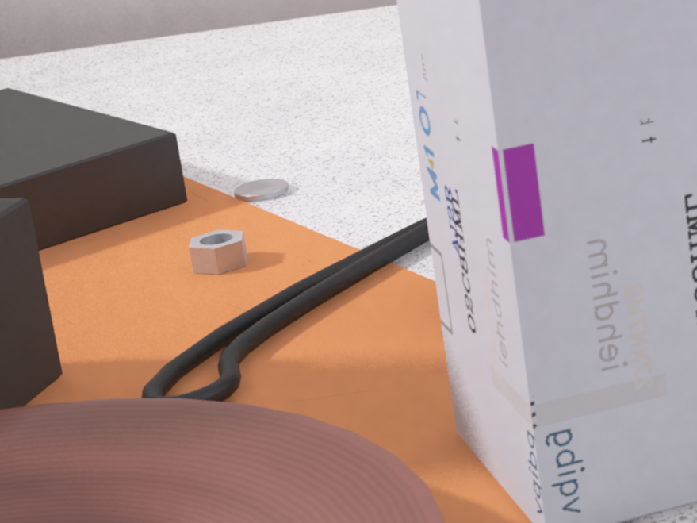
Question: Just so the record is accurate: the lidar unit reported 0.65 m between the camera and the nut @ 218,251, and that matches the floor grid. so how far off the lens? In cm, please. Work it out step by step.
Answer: Depth = 65.0 cm (from the question)
There's nothing to calculate: the depth is 65.0 cm.
